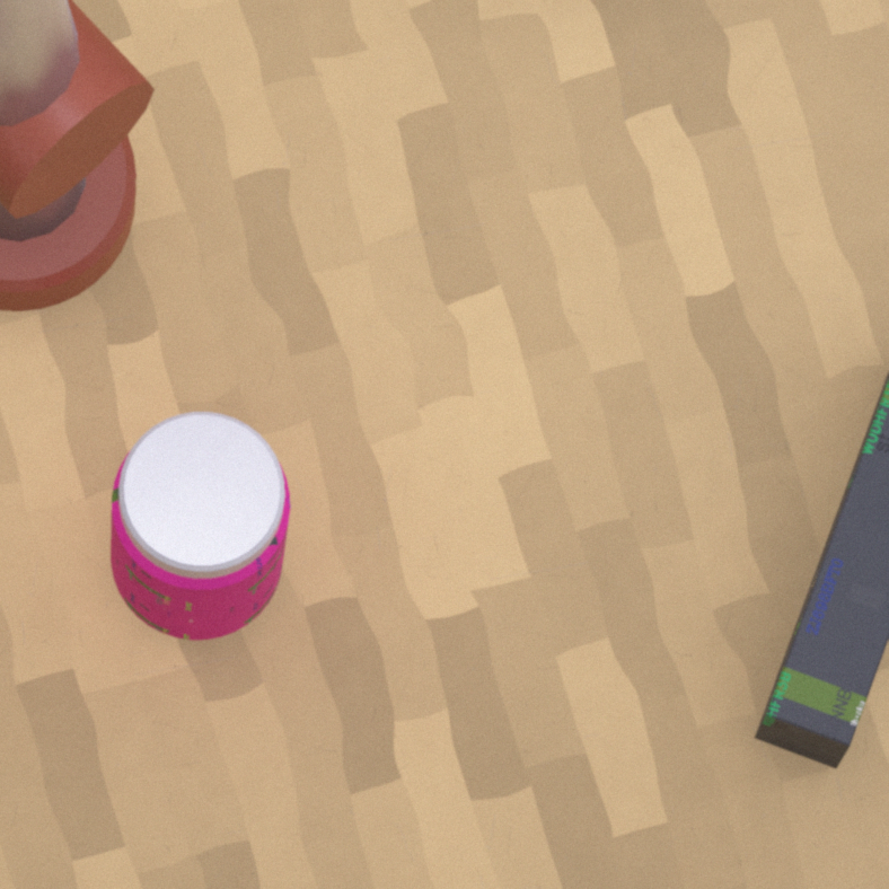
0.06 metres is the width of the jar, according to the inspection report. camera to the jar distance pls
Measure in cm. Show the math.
Real size = 6.0 cm (your figure)
Edges: (111, 525), (287, 525)
Size in pixels = 287 − 111 = 176 px
Focal length ≈ 5700 px
Depth = focal length × real size ÷ size in pixels = 5700 × 6.0 ÷ 176 = 194.3 cm
